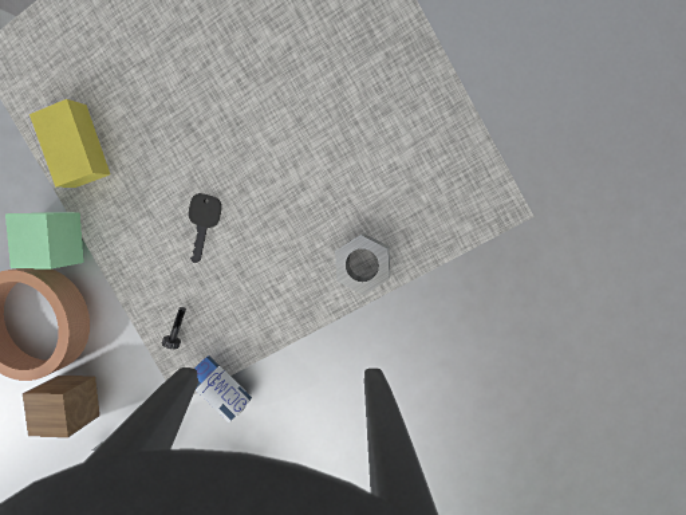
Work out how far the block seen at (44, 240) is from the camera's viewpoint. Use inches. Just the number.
13.2

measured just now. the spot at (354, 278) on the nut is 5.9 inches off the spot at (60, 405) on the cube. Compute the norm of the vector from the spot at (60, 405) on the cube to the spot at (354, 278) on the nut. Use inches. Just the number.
5.9

